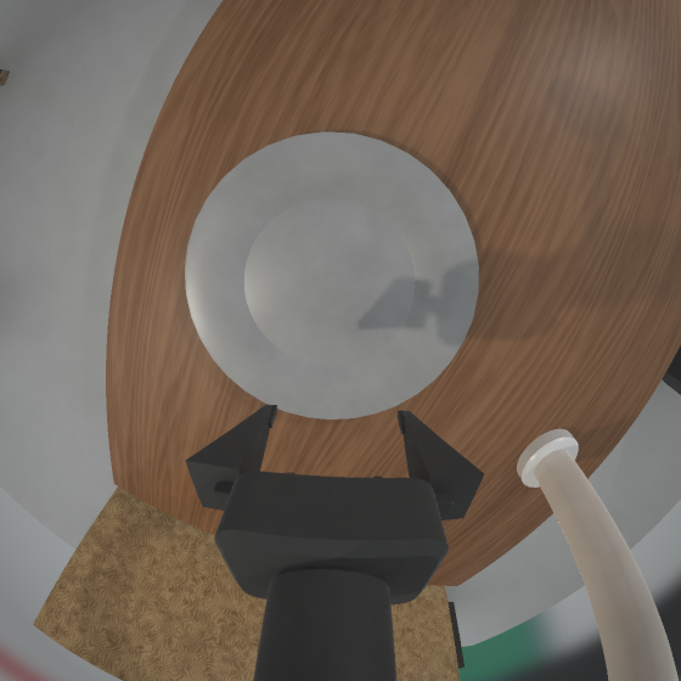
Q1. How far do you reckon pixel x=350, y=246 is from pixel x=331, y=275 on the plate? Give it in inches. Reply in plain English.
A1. The distance is about 1.2 in.

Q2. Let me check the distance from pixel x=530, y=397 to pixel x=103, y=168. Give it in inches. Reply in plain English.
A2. The distance is about 55.7 in.

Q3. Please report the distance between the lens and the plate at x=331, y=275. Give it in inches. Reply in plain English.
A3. It's about 9.9 in away.

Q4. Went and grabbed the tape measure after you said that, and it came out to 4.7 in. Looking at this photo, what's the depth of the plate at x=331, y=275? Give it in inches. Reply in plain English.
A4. The depth is 4.7 in.

